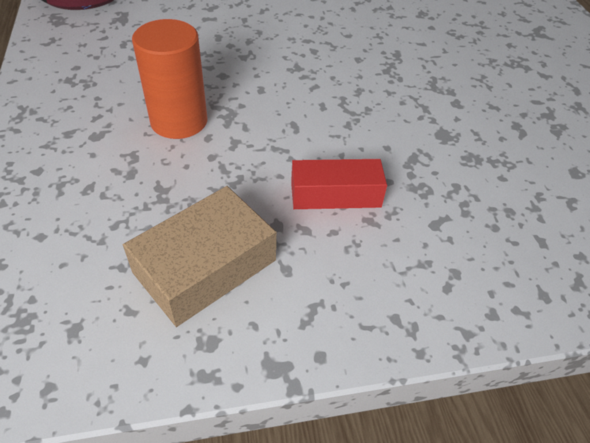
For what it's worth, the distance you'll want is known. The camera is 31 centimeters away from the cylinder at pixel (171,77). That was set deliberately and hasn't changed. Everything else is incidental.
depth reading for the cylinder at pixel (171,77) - 31 centimeters
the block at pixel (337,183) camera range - 29.8 centimeters
